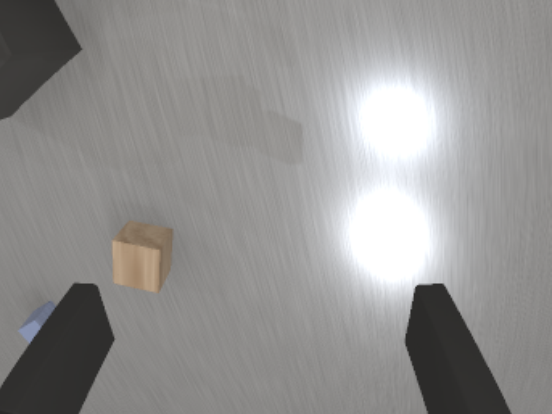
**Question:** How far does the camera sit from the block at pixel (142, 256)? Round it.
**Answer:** 19 centimeters

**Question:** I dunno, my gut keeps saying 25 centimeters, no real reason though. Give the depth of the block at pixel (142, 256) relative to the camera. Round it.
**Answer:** 19 centimeters

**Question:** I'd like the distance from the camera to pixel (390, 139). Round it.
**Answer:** 18 centimeters

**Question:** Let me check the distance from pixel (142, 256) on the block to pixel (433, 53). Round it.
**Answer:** 17 centimeters

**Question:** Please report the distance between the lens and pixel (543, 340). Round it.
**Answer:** 23 centimeters

